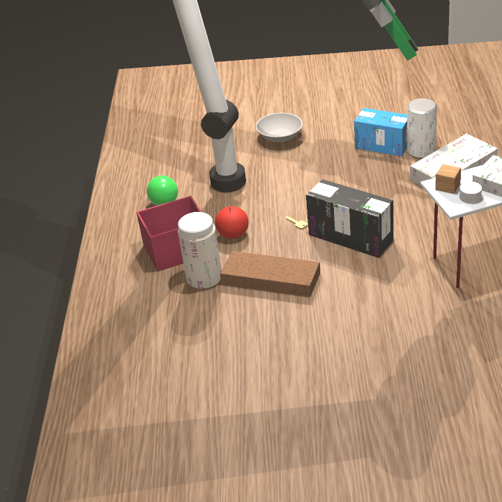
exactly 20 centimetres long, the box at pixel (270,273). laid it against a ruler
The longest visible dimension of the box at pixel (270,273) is 20 centimetres.
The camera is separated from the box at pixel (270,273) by 197 centimetres.
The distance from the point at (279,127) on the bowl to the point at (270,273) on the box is 62 centimetres.
